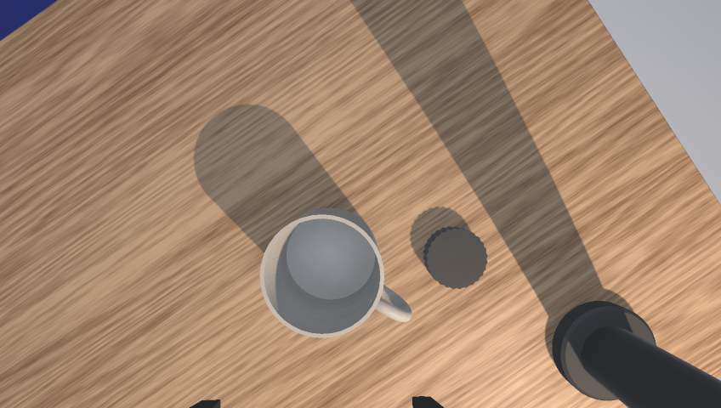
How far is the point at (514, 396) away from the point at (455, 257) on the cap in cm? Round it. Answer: 16 centimeters
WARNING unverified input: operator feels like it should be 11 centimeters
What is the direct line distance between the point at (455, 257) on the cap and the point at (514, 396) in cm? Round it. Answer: 16 centimeters
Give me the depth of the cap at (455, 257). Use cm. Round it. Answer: 37 centimeters
